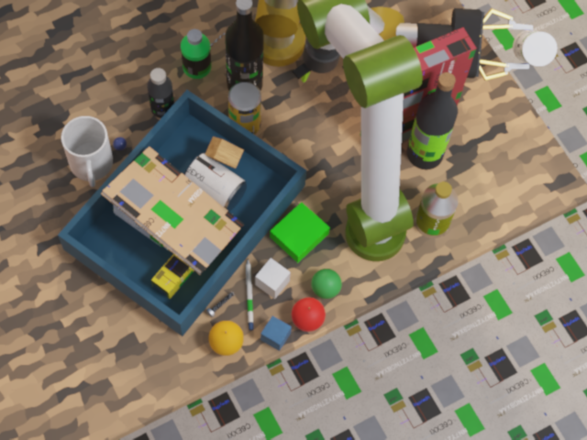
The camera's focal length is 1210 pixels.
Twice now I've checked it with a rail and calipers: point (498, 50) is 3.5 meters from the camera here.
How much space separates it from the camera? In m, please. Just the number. 3.5
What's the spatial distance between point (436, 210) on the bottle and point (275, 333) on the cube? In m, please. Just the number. 0.38
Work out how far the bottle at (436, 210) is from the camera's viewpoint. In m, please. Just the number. 2.27
